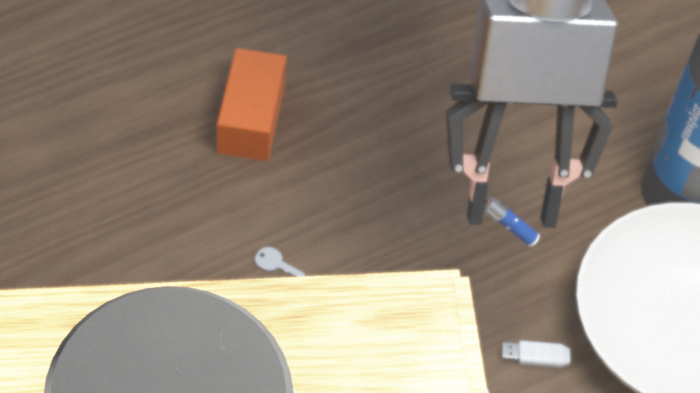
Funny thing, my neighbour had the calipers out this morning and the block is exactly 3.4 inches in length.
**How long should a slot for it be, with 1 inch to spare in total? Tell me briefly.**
Going by the figure you gave, it's 4.4 inches.

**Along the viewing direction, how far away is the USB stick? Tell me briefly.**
It's 44.5 inches away.

